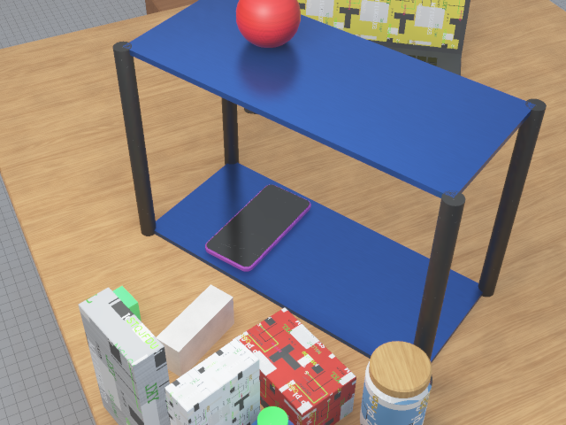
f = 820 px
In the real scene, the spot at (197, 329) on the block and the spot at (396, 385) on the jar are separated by 0.252 meters, point to point.
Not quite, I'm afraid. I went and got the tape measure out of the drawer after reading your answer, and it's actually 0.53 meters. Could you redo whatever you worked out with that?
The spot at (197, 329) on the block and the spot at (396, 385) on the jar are 0.53 meters apart.
